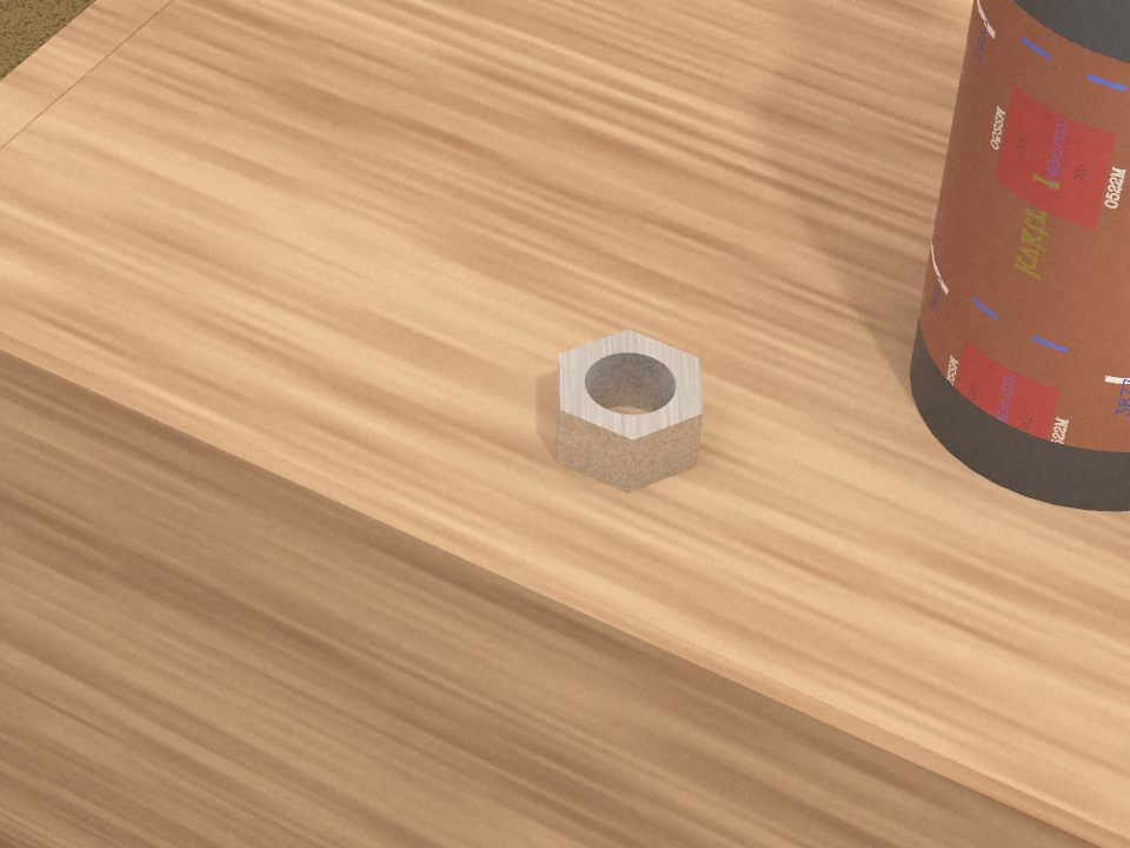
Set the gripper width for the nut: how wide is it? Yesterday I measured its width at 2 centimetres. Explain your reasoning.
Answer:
Physical size ~ 2.0 cm (as stated)
So the width is 2.0 cm.
